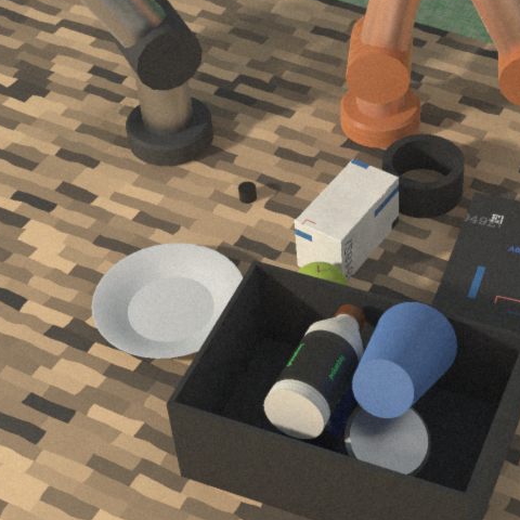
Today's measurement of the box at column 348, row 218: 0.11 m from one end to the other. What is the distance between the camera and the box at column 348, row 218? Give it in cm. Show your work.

True span = 11.0 cm (your figure)
Edges: (311, 261), (388, 173)
Apparent span = sqrt((388 - 311)^2 + (261 - 173)^2) = 117 px
Focal length: about 1290 px
Distance from the camera = focal length * true span / apparent span = 1290 * 11.0 / 117 = 121.3 cm
